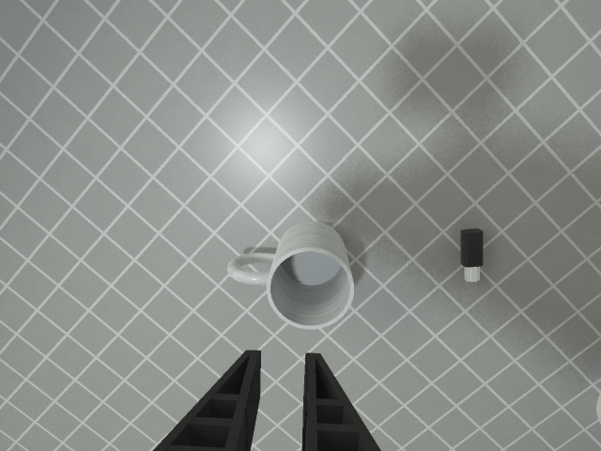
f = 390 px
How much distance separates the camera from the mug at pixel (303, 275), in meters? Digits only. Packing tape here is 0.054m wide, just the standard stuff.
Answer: 0.375
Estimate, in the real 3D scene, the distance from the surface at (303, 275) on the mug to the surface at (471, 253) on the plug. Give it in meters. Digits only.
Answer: 0.154
